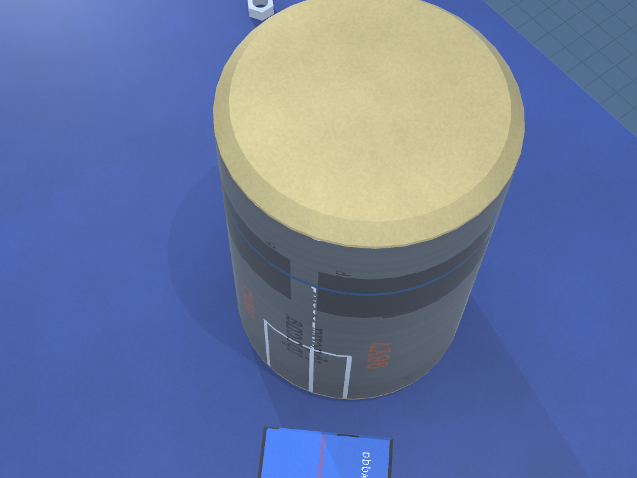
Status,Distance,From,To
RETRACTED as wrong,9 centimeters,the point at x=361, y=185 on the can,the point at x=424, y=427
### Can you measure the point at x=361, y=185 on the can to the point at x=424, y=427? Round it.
Around 11 centimeters

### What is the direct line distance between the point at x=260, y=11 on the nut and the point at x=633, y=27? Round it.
Around 131 centimeters

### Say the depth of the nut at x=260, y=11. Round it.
Around 37 centimeters

